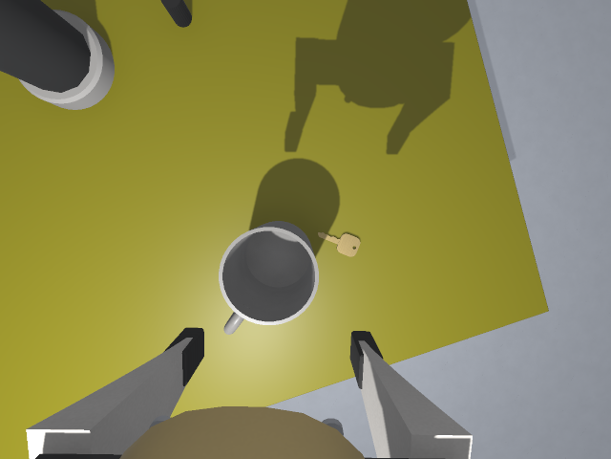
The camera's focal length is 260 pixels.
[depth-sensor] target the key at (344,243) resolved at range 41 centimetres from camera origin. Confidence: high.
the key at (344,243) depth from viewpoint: 41 centimetres
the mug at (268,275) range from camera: 41 centimetres
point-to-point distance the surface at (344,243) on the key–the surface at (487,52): 170.2 centimetres
